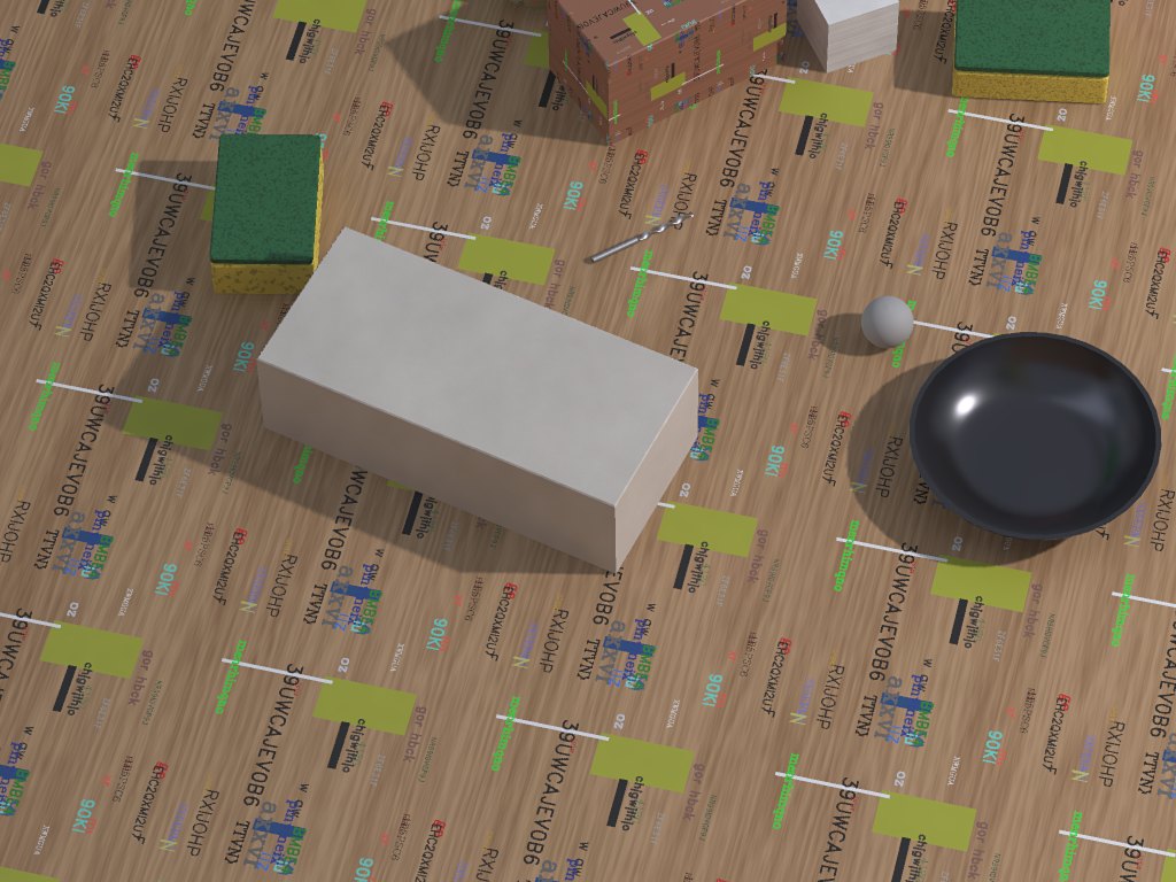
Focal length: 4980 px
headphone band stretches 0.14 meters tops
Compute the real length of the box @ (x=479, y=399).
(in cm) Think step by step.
Depth ≈ 277.1 cm
Opposite edges: (284, 316), (672, 477)
Apparent size = √((672 − 284)² + (477 − 316)²) = 420 px
True size = depth × apparent size ÷ focal length = 277.1 × 420 ÷ 4980 = 23.4 cm
